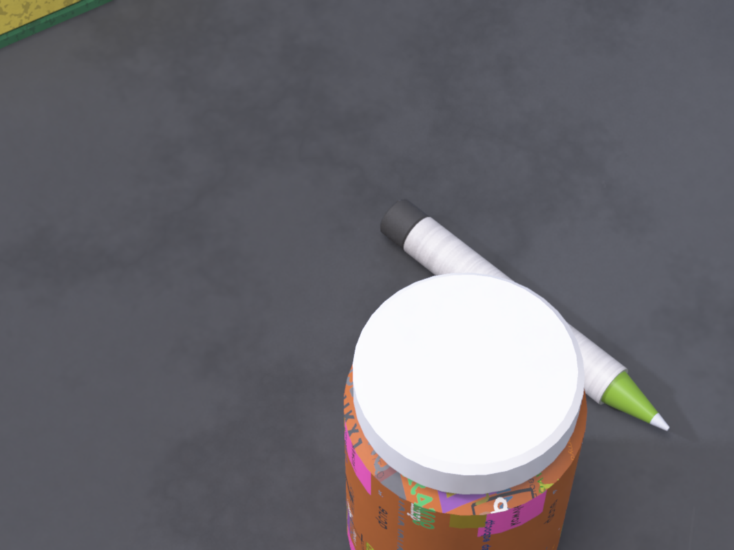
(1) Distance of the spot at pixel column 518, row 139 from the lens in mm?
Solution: 591
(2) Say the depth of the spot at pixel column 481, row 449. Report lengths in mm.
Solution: 414
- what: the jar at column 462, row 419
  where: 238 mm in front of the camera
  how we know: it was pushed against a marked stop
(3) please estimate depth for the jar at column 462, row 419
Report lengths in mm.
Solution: 238
